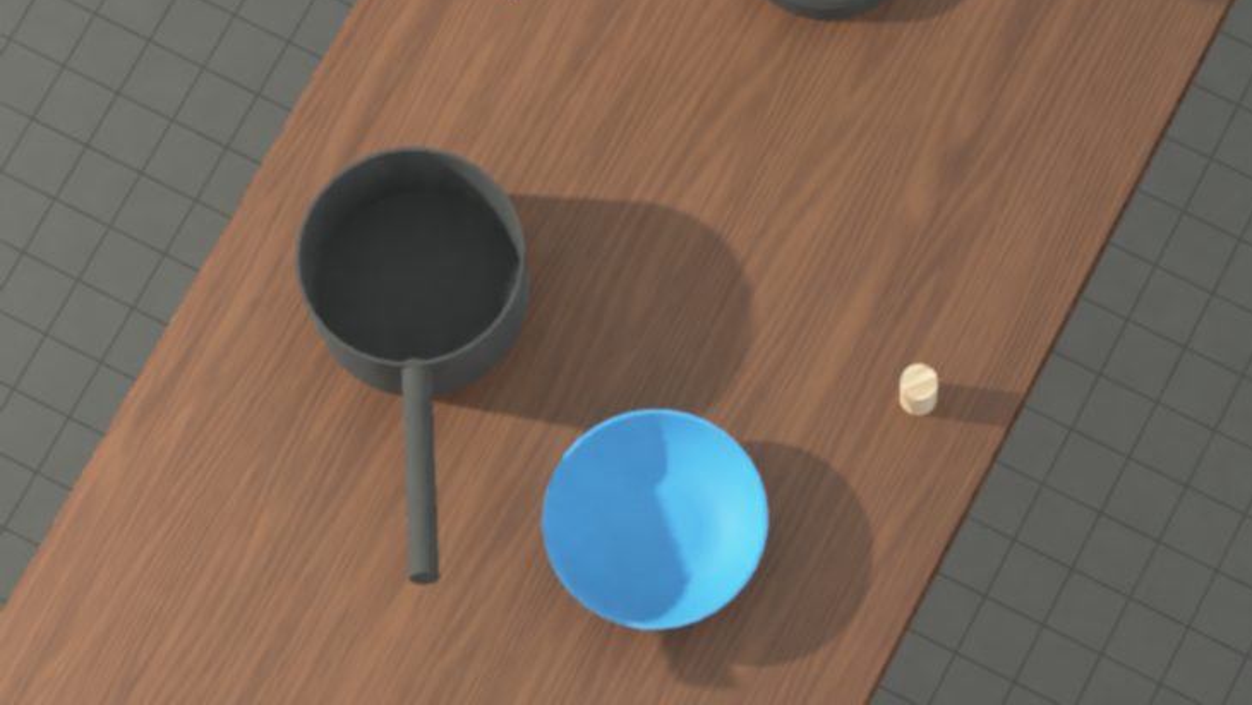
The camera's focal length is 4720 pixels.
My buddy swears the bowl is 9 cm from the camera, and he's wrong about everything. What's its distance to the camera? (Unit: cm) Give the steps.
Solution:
Actual size: about 16.5 cm
Edge pixels: (542, 519), (765, 519)
Apparent size = 765 - 542 = 223 px
Depth = focal length * actual size / apparent size = 4720 * 16.5 / 223 = 349.2 cm
